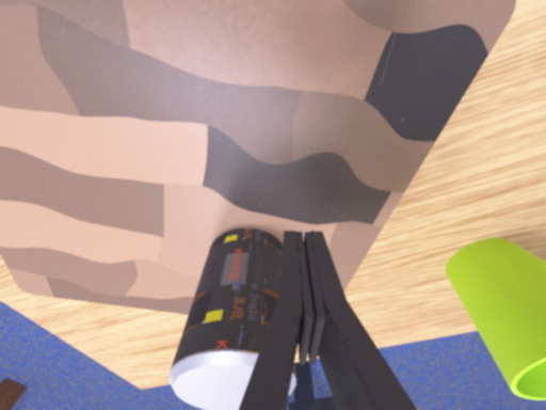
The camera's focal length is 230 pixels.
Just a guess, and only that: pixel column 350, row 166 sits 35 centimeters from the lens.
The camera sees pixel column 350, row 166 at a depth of 18 centimeters.
